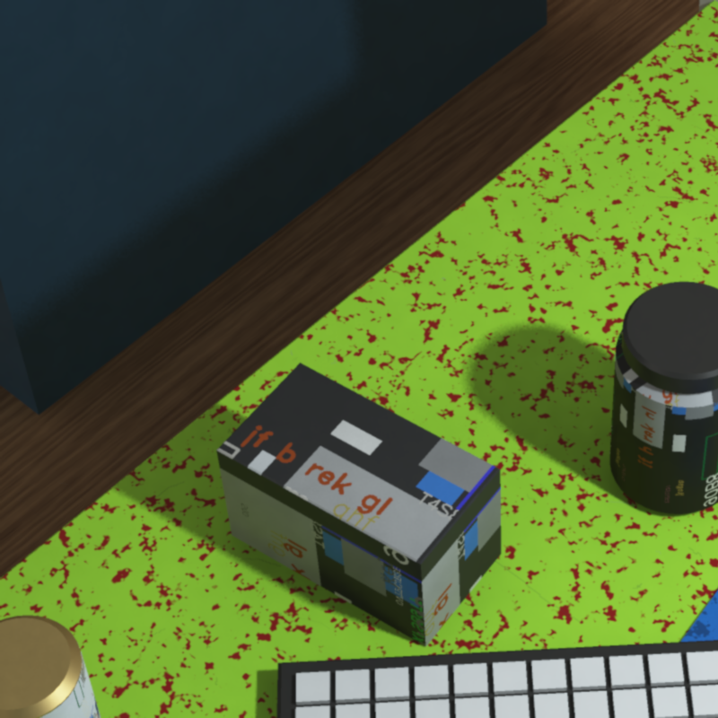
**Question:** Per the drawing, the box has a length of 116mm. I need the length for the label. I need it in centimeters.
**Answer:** 11.6

